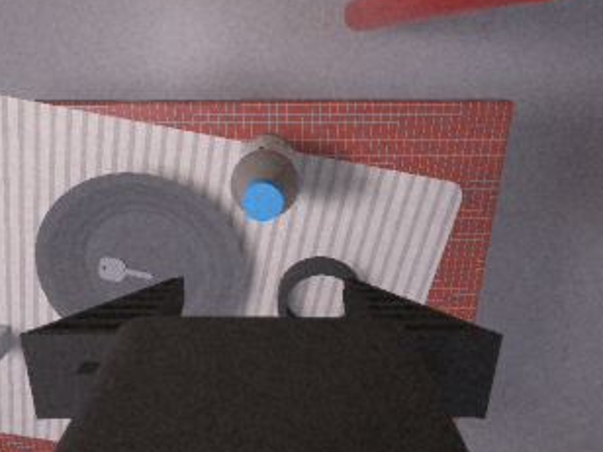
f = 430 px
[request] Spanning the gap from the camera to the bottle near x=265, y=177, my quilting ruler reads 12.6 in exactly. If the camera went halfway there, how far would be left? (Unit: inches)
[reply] 6.3 in
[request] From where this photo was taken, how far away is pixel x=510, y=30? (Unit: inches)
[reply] 46.9 in
